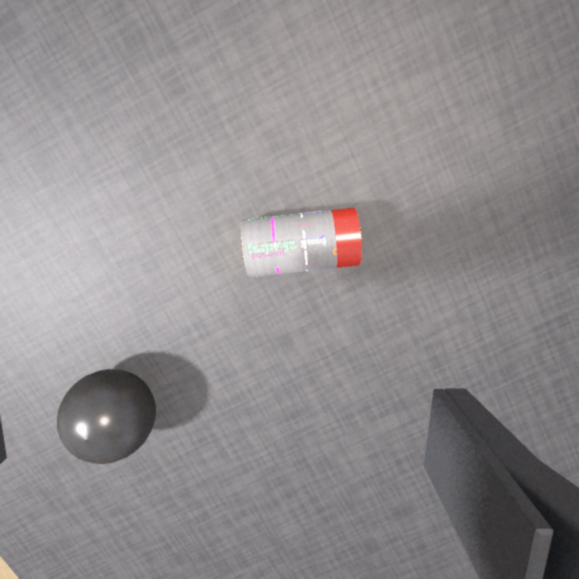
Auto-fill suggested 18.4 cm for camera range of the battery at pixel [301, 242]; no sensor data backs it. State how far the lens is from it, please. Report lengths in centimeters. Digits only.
17.4
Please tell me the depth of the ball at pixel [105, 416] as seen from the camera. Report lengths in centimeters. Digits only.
17.8
